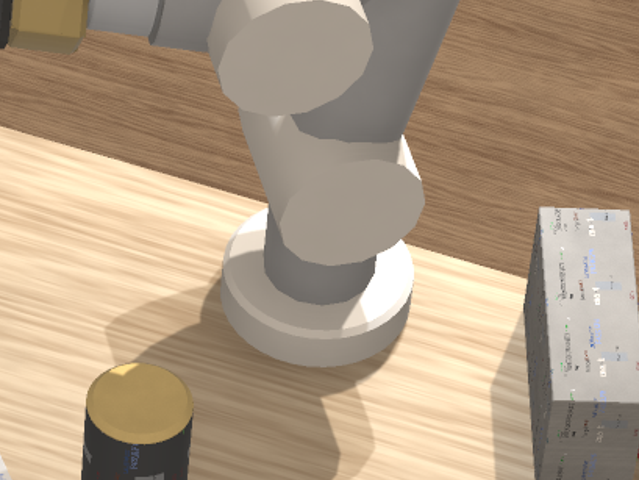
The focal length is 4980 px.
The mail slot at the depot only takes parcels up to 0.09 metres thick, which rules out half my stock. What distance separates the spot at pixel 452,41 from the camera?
Around 4.42 metres.
